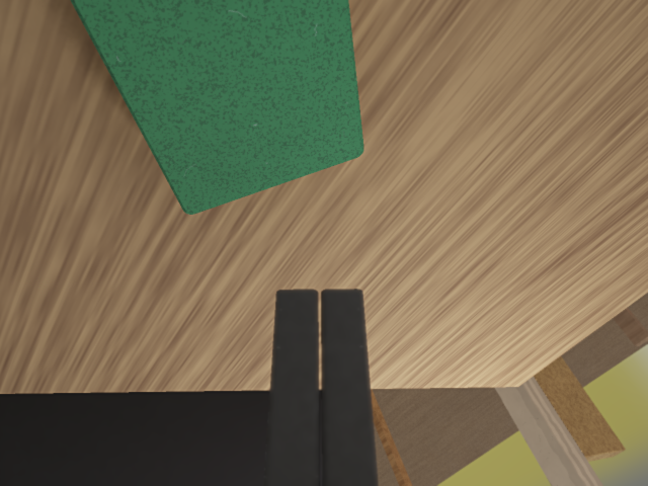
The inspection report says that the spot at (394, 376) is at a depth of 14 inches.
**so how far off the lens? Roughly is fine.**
14 inches.

